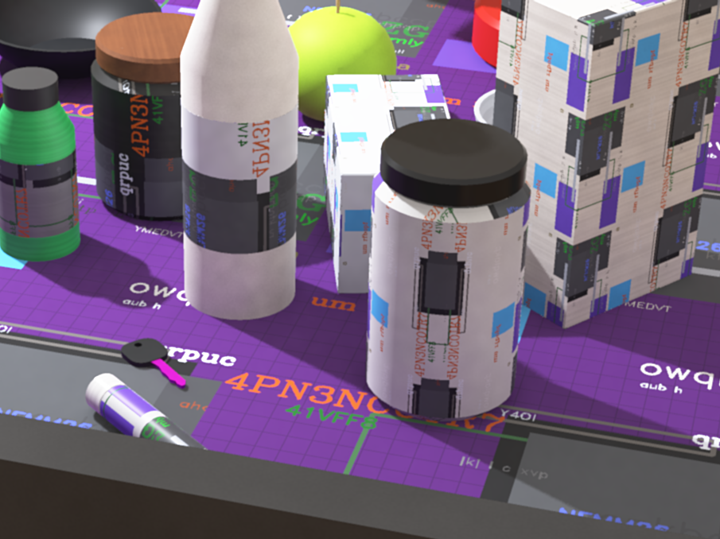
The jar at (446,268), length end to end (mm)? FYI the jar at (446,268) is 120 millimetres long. 120
